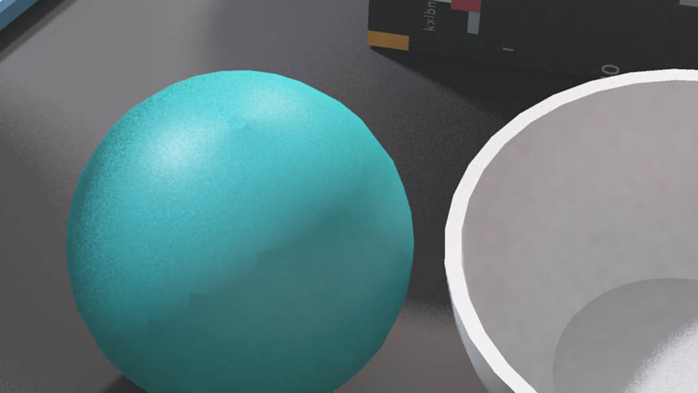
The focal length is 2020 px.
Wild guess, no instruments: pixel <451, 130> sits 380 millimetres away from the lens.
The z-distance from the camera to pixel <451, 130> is 457 millimetres.
